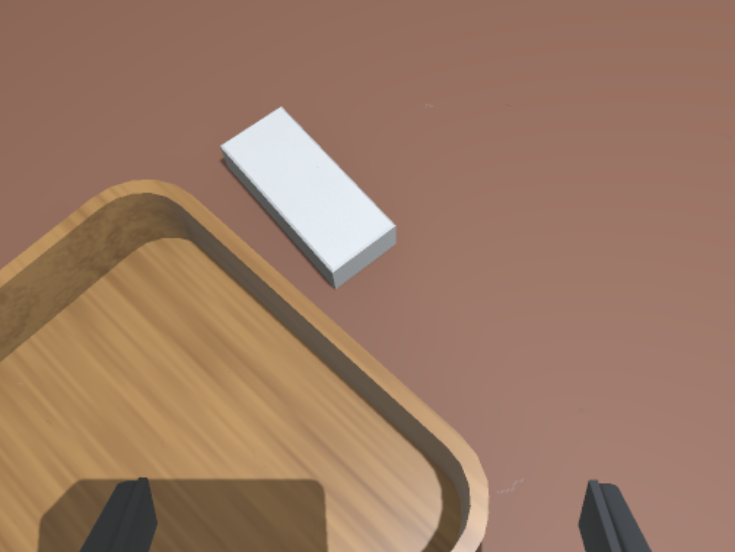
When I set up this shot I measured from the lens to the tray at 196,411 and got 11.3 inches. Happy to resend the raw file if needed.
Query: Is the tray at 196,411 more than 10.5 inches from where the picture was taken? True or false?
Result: True
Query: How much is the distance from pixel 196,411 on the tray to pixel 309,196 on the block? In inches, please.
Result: The direct distance between pixel 196,411 on the tray and pixel 309,196 on the block works out to 3.9 inches.
